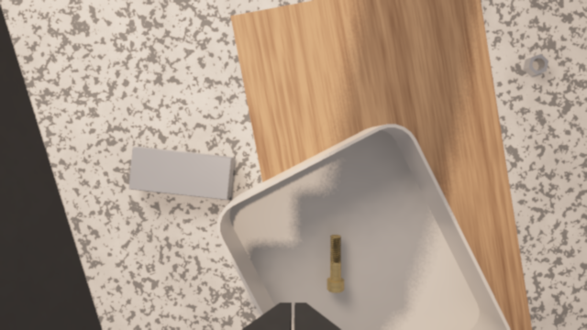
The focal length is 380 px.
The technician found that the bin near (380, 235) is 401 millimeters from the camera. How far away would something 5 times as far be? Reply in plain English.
That comes to 2005 millimeters.

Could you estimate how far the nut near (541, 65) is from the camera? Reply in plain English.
It's 392 millimeters away.

